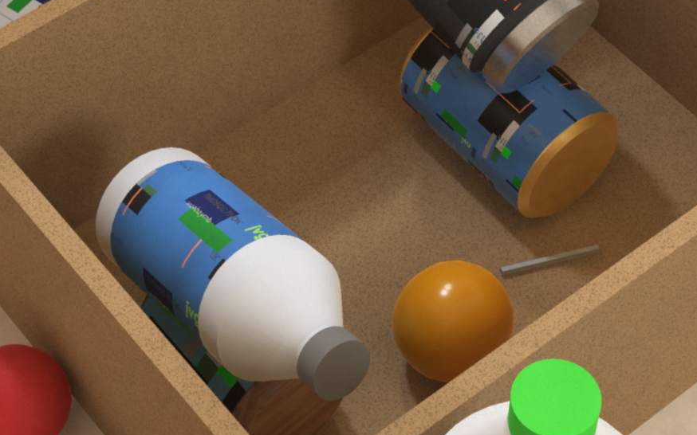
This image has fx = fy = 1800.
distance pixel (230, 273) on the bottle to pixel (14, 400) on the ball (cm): 16.1
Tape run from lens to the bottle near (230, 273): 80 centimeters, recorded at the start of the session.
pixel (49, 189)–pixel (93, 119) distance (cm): 4.8
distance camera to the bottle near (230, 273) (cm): 80
